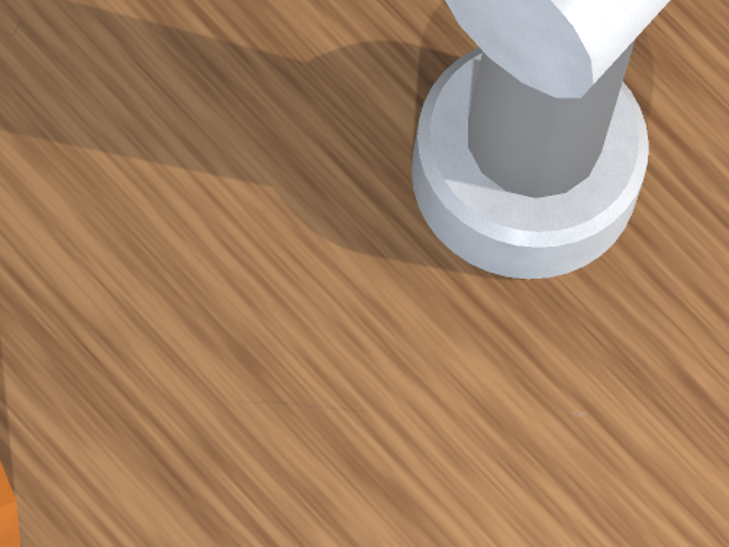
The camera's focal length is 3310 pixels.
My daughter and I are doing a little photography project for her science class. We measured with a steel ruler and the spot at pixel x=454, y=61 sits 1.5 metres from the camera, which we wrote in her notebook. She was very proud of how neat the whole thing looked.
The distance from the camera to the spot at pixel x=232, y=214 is 1.463 metres.
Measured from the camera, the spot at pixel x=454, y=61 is 1.5 metres away.
